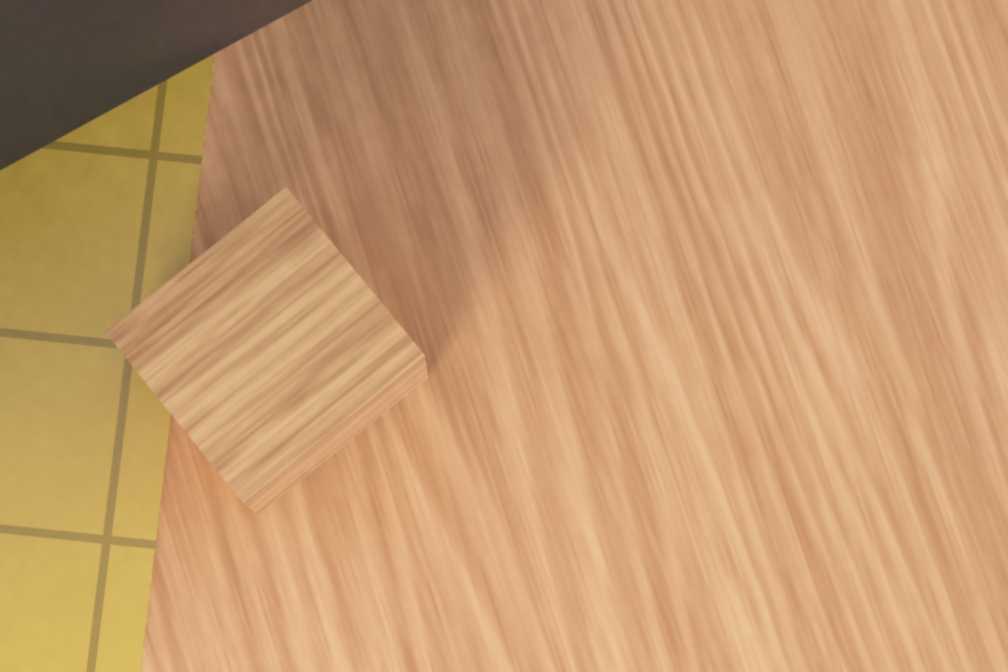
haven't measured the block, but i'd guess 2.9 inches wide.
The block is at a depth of 20.9 inches.
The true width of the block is 1.9 inches.
